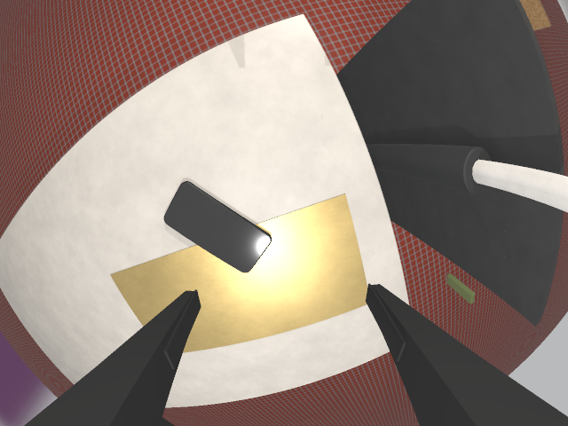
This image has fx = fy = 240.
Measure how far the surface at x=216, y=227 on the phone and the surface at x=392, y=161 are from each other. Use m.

0.502m

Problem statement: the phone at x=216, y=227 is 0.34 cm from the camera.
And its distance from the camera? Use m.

Roughly 0.344m. The 0.34 cm figure must have the wrong number or unit.

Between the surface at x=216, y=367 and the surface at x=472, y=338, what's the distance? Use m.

2.375m

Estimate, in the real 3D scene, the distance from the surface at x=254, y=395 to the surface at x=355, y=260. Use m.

0.432m

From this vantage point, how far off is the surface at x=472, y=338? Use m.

1.54m

